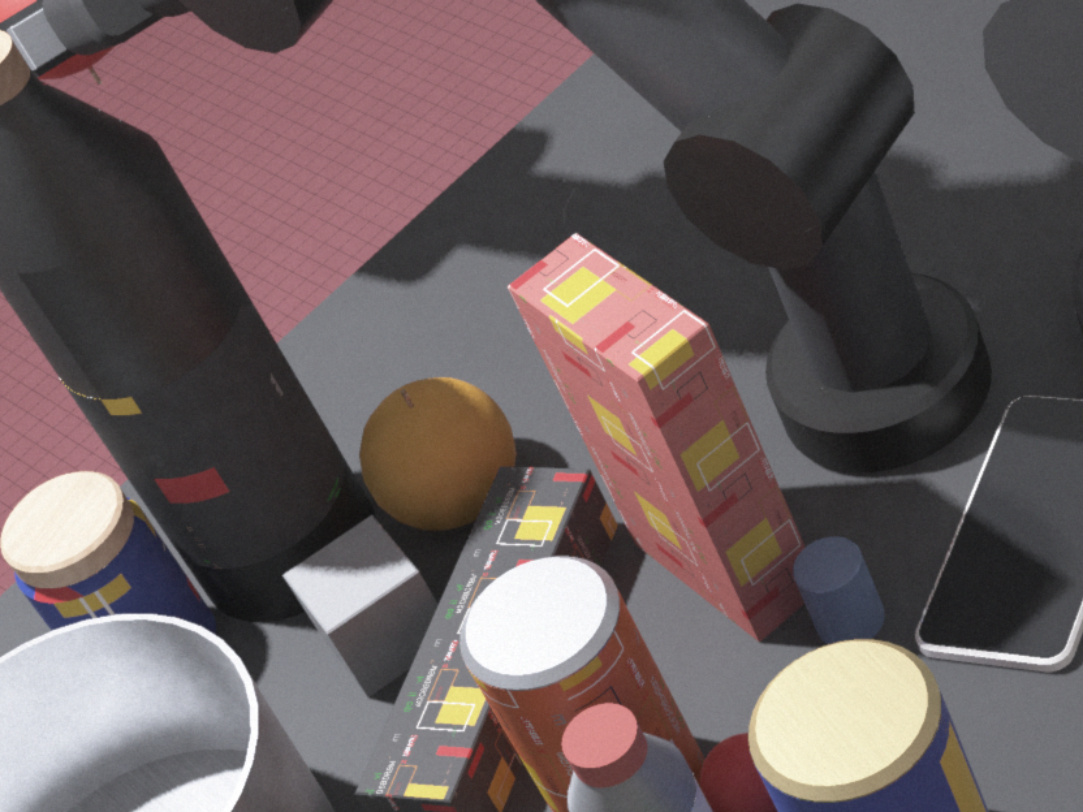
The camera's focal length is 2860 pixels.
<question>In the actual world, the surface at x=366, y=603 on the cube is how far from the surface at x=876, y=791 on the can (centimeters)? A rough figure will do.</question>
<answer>31 centimeters</answer>
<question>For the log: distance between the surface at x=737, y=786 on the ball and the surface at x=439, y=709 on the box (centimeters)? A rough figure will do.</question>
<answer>15 centimeters</answer>
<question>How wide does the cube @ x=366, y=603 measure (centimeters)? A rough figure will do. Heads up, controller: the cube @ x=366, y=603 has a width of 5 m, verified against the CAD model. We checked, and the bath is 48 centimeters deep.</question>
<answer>About 5 centimeters, going by the photo. Is 5 m a typo?</answer>
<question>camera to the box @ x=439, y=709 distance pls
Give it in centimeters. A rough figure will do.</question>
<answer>121 centimeters</answer>
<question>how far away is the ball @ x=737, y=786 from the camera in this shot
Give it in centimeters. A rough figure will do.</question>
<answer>115 centimeters</answer>
